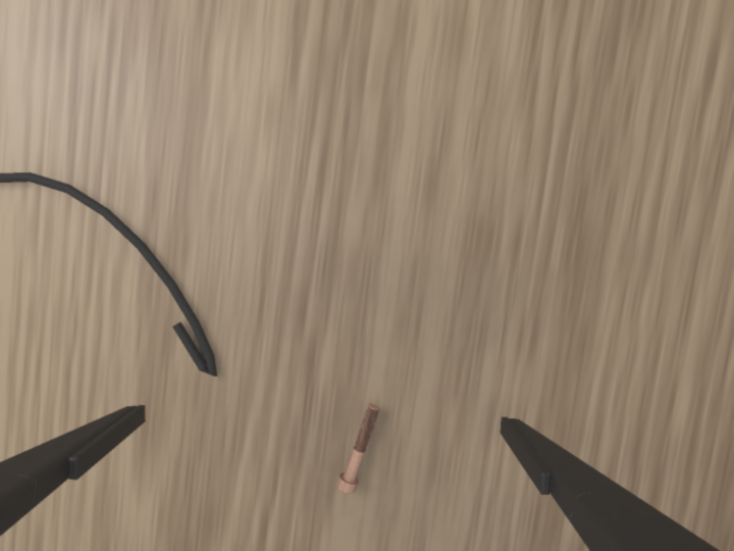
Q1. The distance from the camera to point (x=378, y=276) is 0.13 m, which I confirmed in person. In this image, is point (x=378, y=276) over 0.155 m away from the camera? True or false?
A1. False.

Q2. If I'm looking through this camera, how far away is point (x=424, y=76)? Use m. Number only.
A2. 0.125

